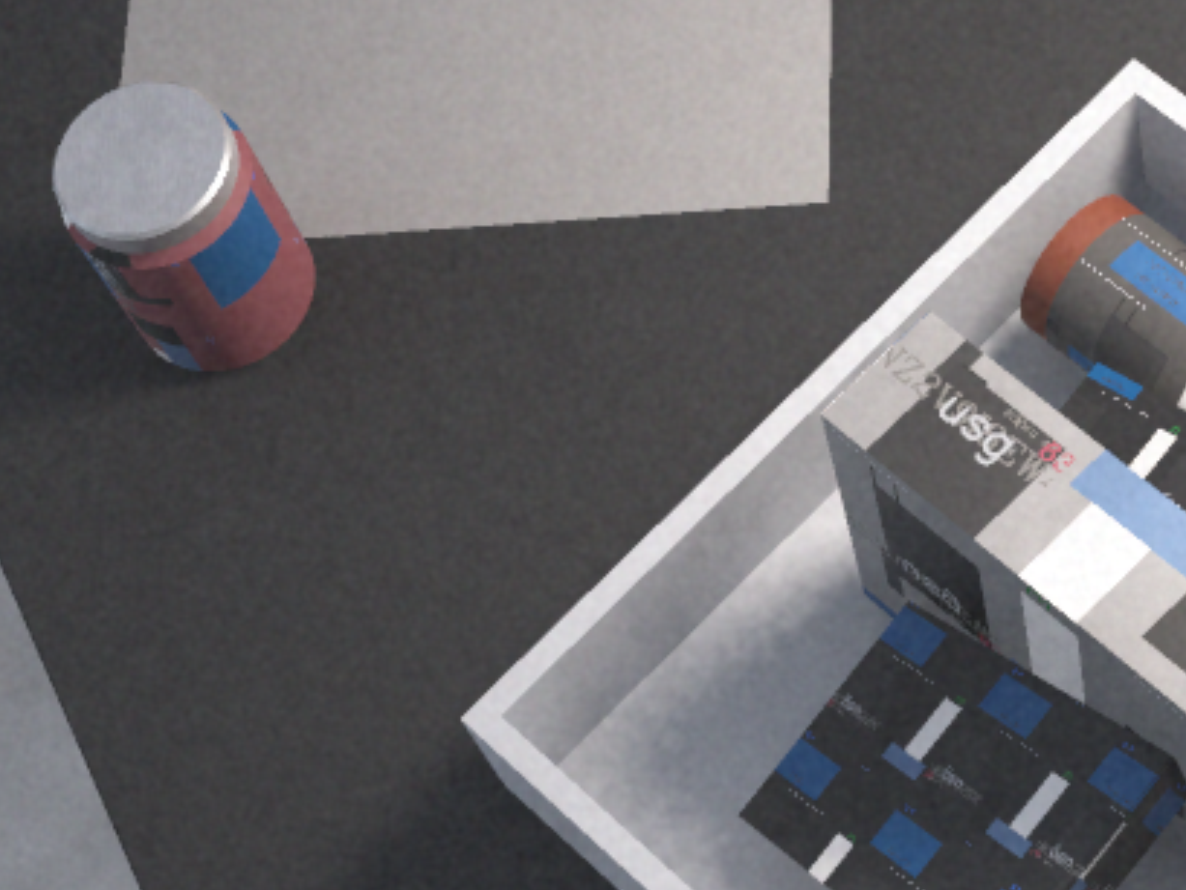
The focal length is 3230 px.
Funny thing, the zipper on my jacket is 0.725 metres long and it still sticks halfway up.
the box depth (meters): 1.191
